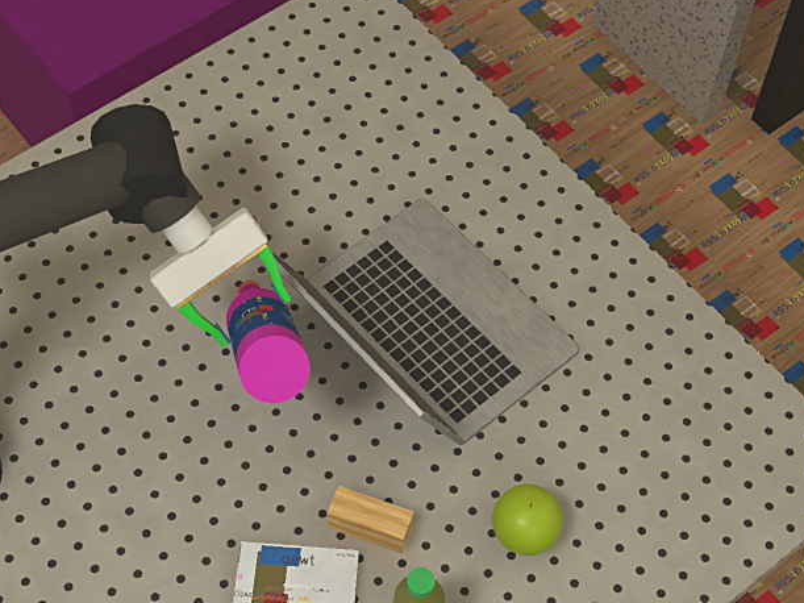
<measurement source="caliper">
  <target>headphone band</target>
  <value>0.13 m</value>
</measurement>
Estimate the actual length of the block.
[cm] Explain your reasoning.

Distance from the camera ≈ 190.1 cm
Edge pixels: (331, 506), (409, 533)
Apparent size = sqrt((409 - 331)^2 + (533 - 506)^2) = 83 px
Focal length ≈ 1610 px
Actual size = distance from the camera * apparent size / focal length = 190.1 * 83 / 1610 = 9.8 cm
